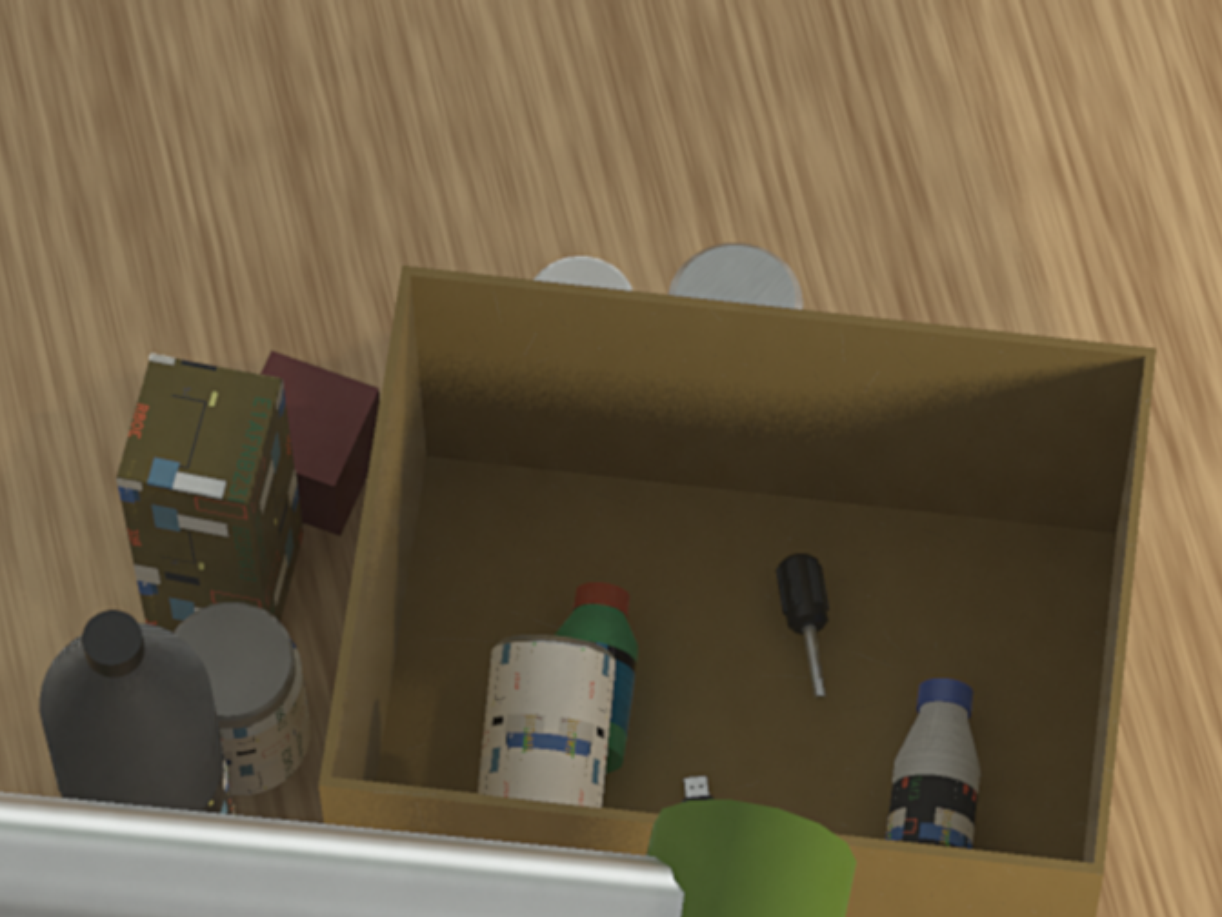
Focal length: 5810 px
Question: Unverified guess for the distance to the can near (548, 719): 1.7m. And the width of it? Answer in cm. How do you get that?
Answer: Depth ≈ 309.2 cm
Edge pixels: (486, 712), (609, 724)
Span in the image = √((609 − 486)² + (724 − 712)²) = 124 px
Actual span = depth × span in the image ÷ focal length = 309.2 × 124 ÷ 5810 = 6.6 cm
